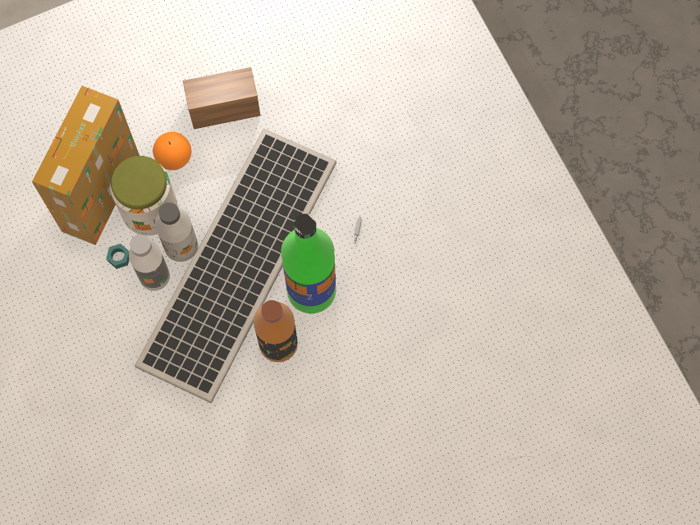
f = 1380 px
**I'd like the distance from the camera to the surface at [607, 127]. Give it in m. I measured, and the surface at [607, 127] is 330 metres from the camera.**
330 metres can't be right. It looks like about 2.9 metres.

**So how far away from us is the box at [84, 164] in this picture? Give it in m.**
2 metres.

